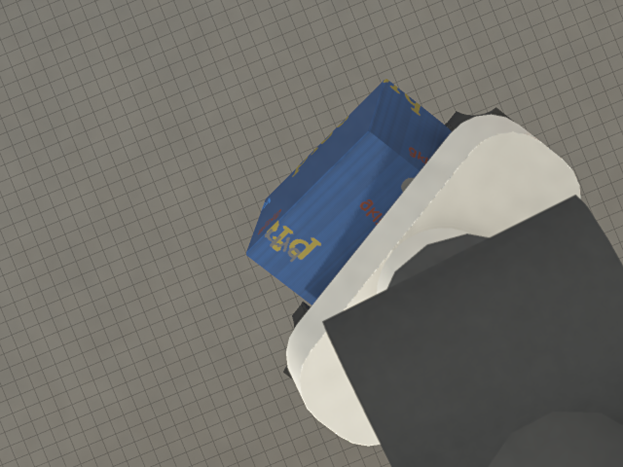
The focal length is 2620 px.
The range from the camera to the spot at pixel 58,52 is 211.3 cm.
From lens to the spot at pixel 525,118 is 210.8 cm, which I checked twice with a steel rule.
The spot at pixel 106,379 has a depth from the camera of 211.2 cm.
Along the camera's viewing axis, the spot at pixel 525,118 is 210.8 cm out.
